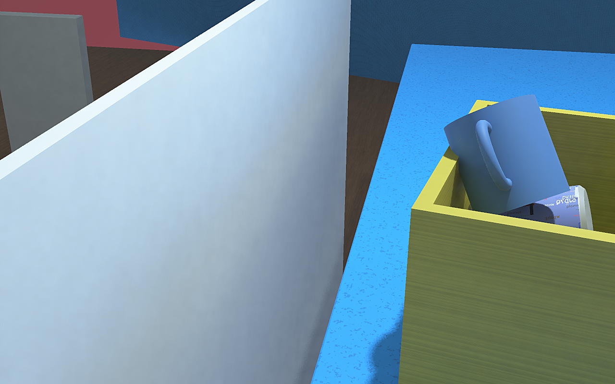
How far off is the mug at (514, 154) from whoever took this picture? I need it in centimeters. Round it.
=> Around 60 cm.
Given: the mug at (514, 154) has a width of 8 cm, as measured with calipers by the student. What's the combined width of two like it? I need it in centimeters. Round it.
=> 16 cm.
